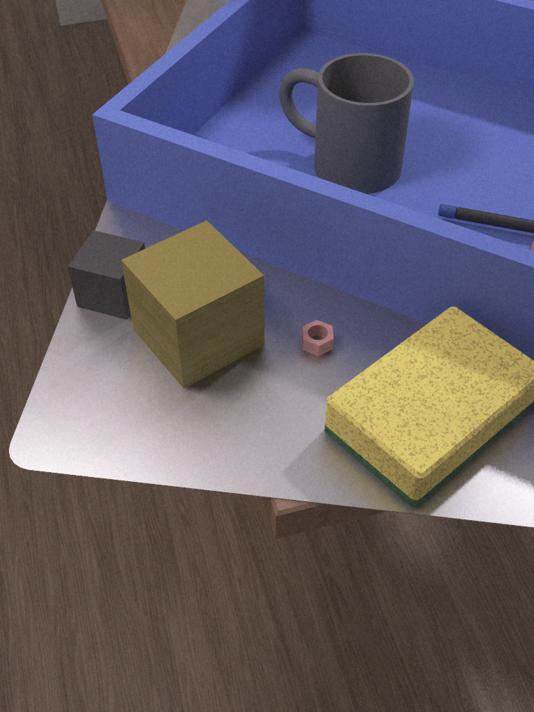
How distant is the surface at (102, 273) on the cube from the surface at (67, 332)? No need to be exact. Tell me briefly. Estimated: 5 centimetres.
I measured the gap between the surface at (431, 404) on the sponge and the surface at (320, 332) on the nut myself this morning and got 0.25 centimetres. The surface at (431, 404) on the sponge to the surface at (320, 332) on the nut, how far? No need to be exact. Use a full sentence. It looks closer to 10 centimetres, so I'd double-check that 0.25 centimetres.
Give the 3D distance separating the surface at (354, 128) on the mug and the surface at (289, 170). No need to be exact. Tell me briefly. ~8 centimetres
